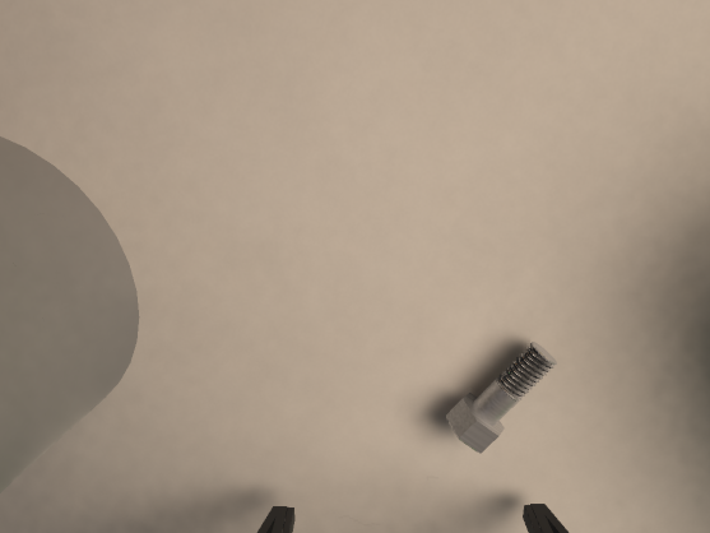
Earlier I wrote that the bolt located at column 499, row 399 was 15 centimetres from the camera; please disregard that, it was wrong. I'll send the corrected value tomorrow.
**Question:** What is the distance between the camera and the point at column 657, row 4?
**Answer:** 9 centimetres

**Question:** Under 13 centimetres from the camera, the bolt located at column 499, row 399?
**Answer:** yes

